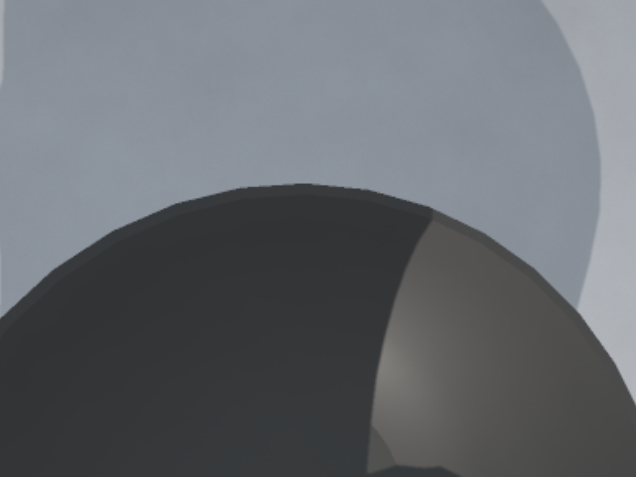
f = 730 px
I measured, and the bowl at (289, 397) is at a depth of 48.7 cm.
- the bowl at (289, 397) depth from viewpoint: 48.7 cm.
